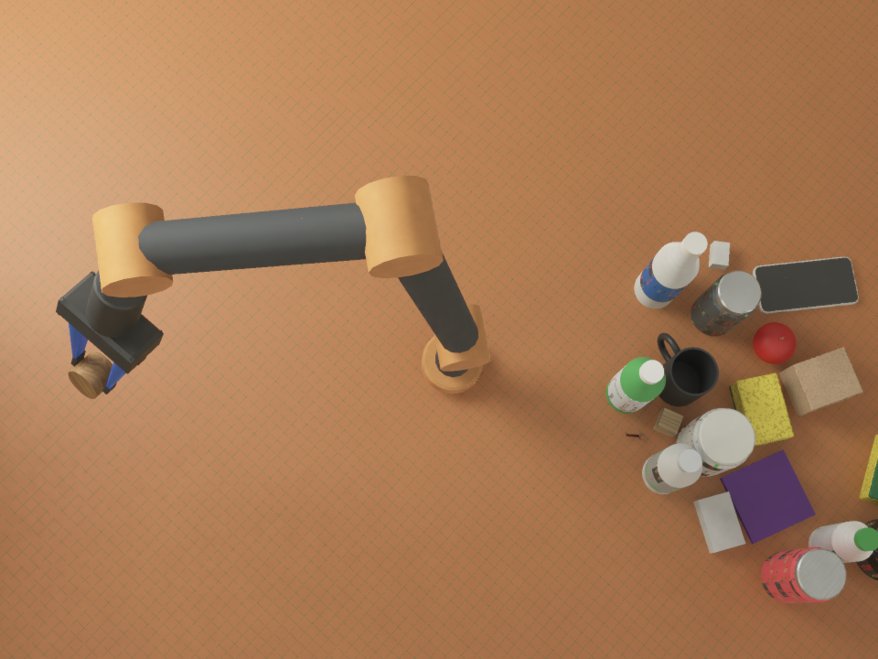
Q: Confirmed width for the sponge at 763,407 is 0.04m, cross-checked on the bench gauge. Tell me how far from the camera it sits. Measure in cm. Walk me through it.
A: Physical span = 4.0 cm (given)
Edge pixels: (745, 415), (784, 404)
Span in pixels = √((784 - 745)² + (415 - 404)²) = 41 px
Focal length ≈ 1230 px
Depth = focal length · physical span / span in pixels = 1230 · 4.0 / 41 = 120.0 cm
